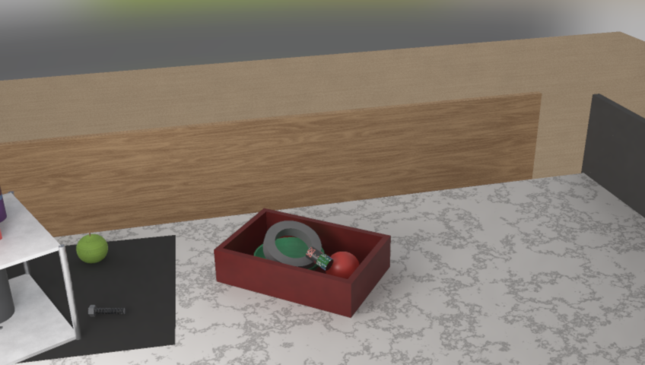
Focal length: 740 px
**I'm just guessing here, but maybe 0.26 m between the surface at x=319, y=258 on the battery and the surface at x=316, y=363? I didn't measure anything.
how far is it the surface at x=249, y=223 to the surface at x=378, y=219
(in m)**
0.33 m

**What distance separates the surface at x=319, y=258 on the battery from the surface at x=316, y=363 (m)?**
0.23 m

